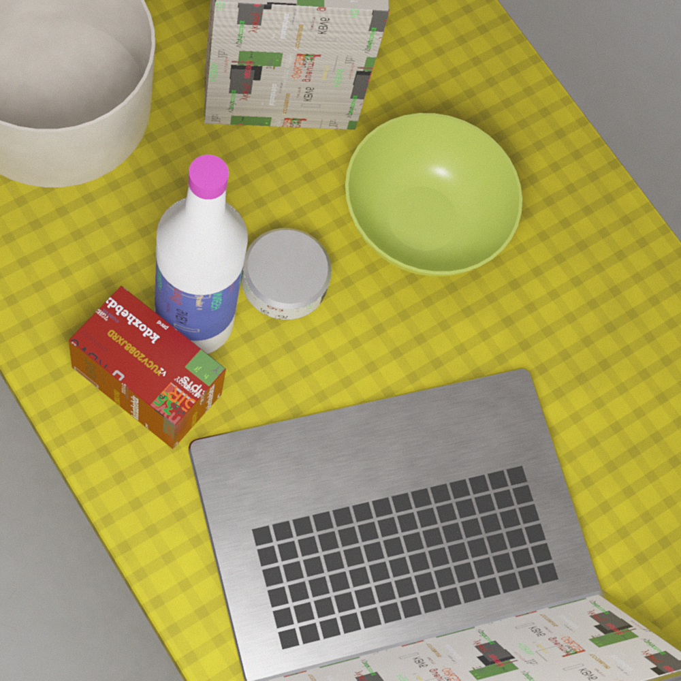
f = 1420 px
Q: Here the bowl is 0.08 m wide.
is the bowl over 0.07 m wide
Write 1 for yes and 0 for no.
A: 1
